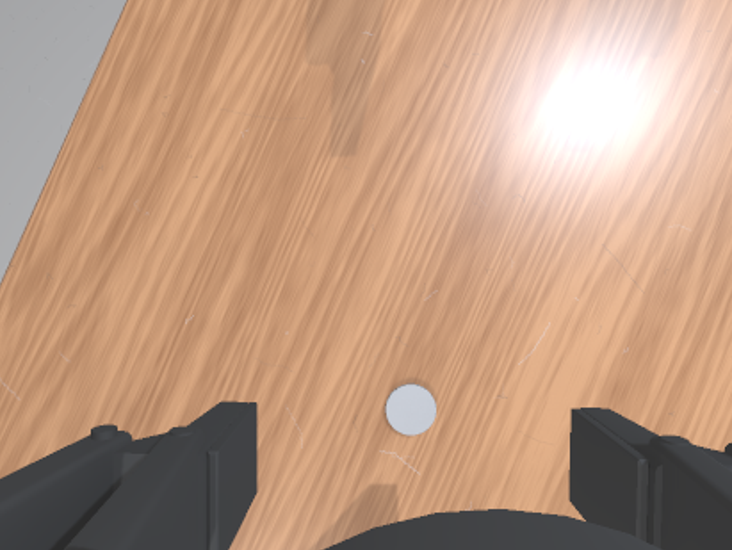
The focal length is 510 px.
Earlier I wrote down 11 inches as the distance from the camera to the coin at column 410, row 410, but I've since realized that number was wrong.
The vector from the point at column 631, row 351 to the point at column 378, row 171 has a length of 4.9 inches.
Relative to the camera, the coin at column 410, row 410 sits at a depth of 8 inches.
